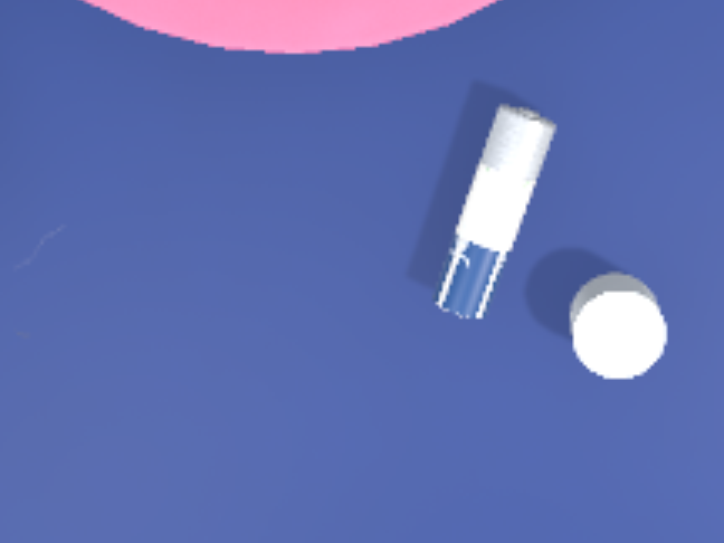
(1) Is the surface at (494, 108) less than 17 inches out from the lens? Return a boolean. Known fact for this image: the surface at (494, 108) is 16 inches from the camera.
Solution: True
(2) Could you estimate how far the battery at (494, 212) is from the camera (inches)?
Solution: 15.5 inches
